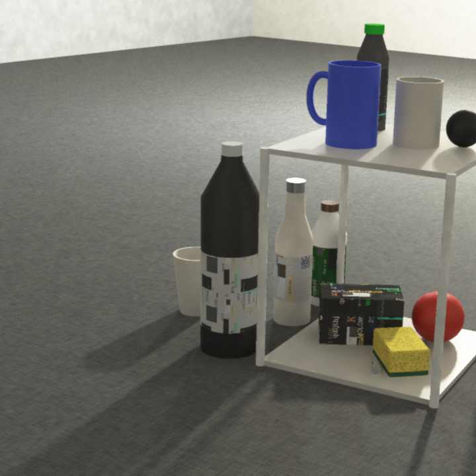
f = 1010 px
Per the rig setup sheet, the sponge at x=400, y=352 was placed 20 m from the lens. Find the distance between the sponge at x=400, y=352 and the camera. 20 m can't be right. It looks like about 1.42 m.
